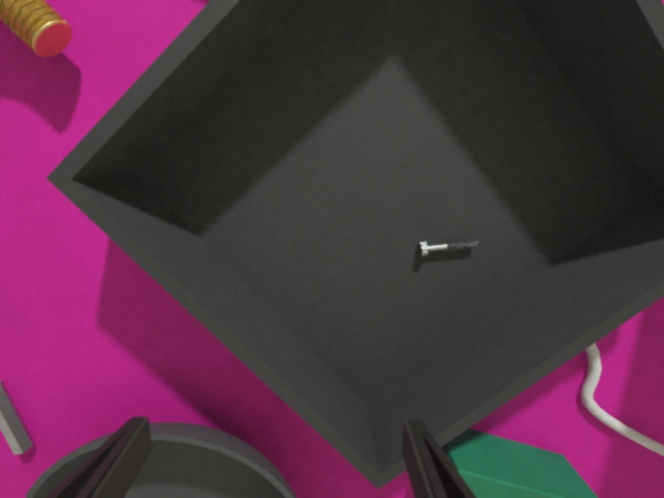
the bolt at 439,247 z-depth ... 16.9cm
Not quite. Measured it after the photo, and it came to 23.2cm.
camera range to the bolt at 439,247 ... 23.2cm
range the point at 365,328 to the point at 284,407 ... 8.8cm
